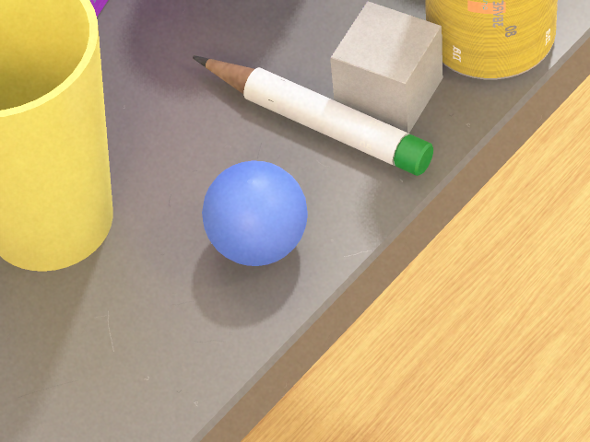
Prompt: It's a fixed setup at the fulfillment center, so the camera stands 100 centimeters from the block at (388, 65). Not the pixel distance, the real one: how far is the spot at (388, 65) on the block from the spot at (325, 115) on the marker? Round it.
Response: 4 centimeters.

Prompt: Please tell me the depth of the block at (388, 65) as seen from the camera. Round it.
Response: 100 centimeters.

